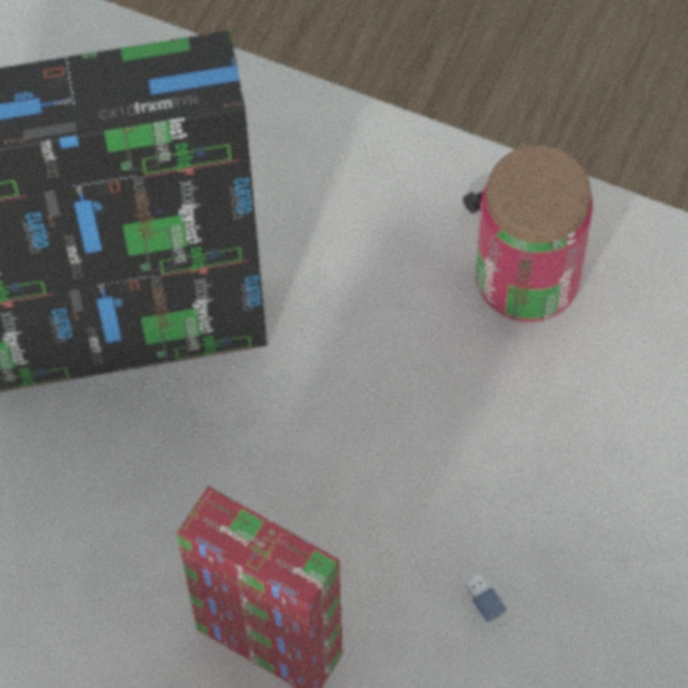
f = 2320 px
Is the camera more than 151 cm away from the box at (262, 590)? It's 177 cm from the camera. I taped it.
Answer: Yes
